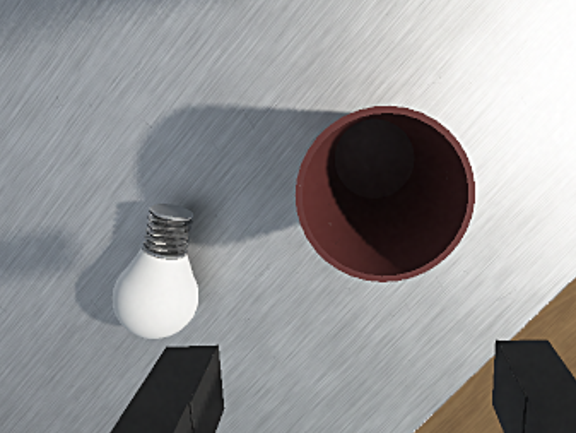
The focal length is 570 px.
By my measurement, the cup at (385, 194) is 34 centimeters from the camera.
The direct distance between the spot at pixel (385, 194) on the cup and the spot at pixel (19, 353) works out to 26.1 centimeters.
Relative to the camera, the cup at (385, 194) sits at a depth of 34 centimeters.
